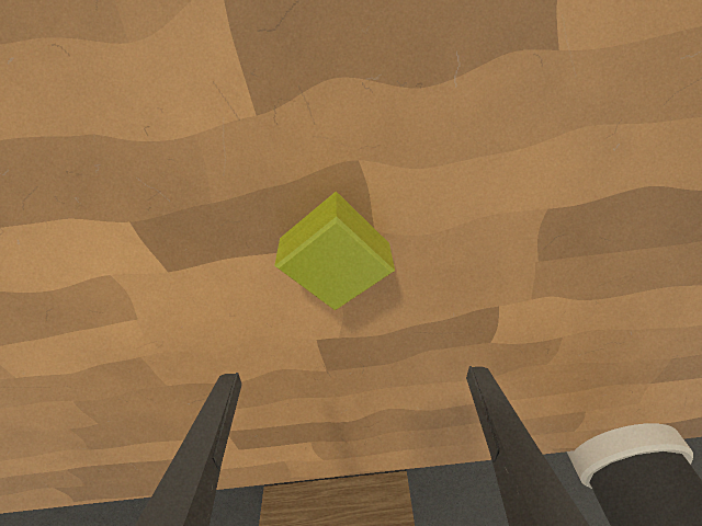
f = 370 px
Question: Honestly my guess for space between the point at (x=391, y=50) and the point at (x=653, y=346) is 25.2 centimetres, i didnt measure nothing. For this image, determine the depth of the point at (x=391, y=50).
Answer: 12.8 centimetres

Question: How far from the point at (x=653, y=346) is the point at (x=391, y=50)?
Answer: 25 centimetres

